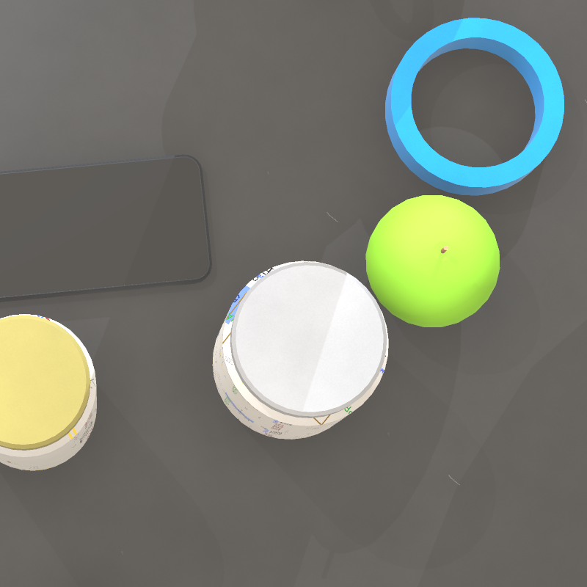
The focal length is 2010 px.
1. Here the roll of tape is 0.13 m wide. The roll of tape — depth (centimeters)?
The roll of tape sits 145.9 centimetres from the camera.
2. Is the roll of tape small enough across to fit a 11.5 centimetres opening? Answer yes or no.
no
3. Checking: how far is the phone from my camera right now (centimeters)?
The depth of the phone is 145 centimetres.
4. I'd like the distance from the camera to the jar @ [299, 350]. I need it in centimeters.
Relative to the camera, the jar @ [299, 350] sits at a depth of 129.3 centimetres.
